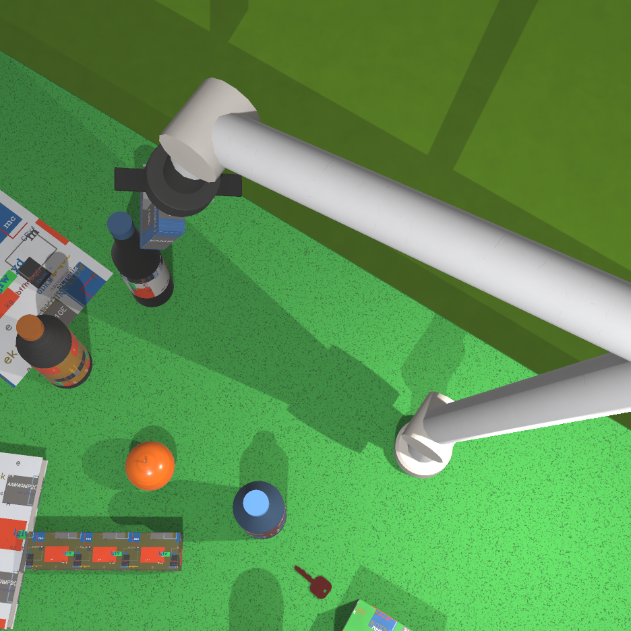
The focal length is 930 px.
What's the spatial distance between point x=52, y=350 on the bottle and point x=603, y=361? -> 726 mm
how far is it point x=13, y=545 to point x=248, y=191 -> 1383 mm
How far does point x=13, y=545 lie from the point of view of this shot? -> 1196 mm
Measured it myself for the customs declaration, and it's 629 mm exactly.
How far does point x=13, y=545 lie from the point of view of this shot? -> 629 mm
